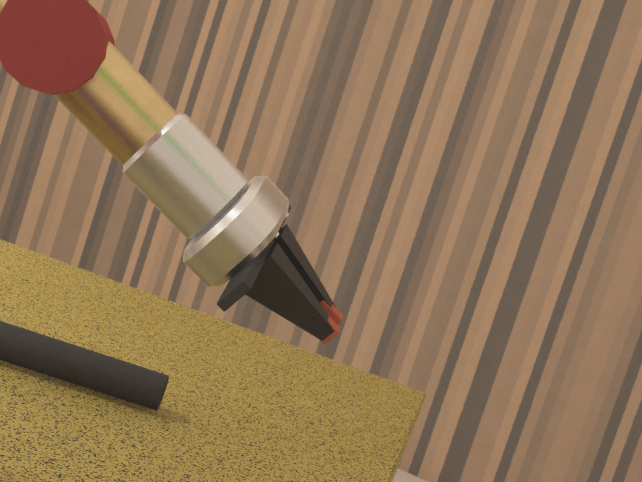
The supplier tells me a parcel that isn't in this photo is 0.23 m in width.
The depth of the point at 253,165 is 3.312 m.
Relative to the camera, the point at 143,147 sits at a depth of 0.53 m.
